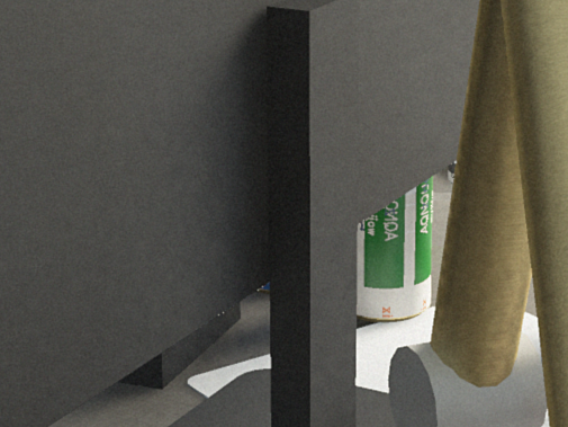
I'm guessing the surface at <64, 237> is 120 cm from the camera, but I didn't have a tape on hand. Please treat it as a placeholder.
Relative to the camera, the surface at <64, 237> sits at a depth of 75 cm.
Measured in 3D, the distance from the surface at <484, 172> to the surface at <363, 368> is 39 cm.
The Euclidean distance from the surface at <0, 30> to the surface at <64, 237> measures 11 cm.
